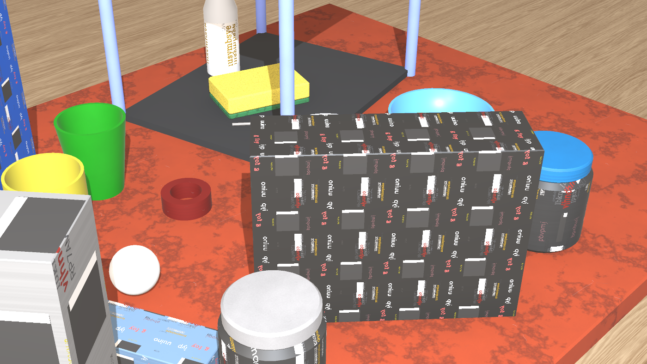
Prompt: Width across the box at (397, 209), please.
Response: For the box at (397, 209), the width is 0.222 m.

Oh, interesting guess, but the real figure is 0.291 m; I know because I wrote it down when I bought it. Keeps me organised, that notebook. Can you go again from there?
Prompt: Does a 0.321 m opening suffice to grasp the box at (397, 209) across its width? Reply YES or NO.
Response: YES

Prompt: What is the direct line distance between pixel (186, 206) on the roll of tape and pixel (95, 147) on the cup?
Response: The straight-line distance between pixel (186, 206) on the roll of tape and pixel (95, 147) on the cup is 0.139 m.

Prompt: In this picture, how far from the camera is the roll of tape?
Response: The roll of tape has a depth from the camera of 1.096 m.

